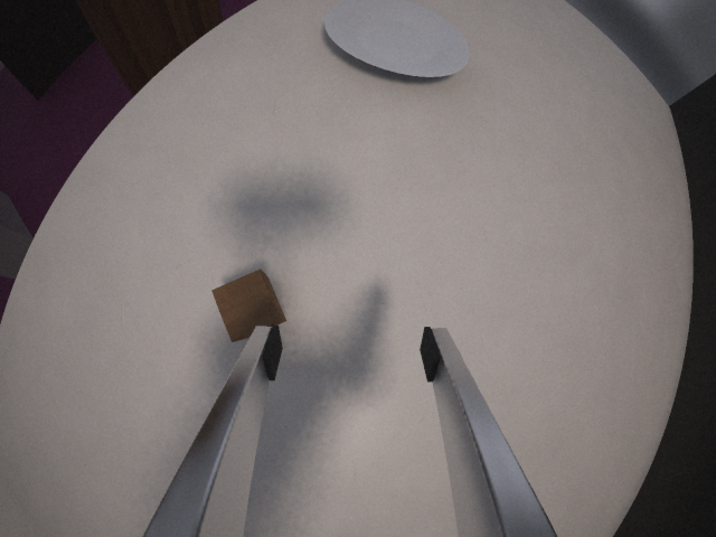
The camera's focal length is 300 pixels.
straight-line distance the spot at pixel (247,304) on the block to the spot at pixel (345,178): 4.3 inches
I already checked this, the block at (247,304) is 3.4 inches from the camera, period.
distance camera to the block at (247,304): 3.4 inches
